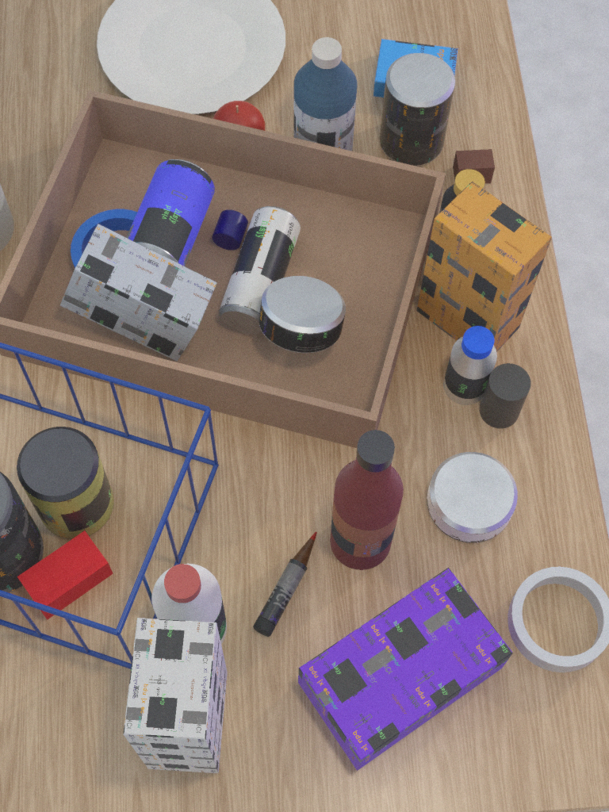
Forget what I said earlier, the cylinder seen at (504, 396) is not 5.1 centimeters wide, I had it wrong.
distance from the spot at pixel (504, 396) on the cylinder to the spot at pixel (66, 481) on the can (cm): 42.5
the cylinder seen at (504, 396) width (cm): 3.8
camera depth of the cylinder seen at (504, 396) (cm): 115.1
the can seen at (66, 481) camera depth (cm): 106.1
